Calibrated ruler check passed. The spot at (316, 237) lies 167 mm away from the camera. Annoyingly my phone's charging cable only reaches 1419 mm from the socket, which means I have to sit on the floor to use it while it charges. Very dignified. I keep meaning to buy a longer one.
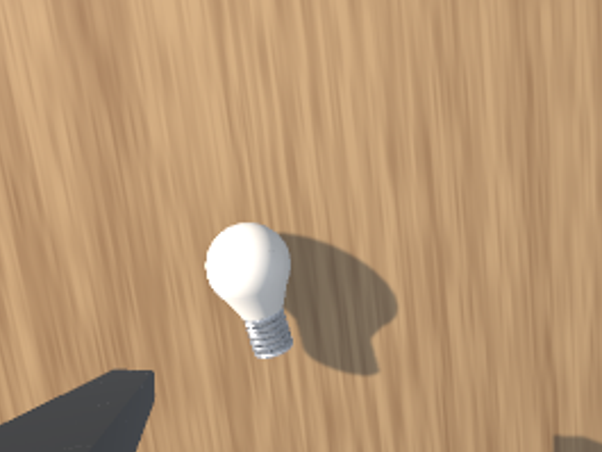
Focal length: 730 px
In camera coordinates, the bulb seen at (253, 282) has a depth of 151 mm.
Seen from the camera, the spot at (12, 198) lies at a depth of 166 mm.
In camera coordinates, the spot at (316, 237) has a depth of 167 mm.
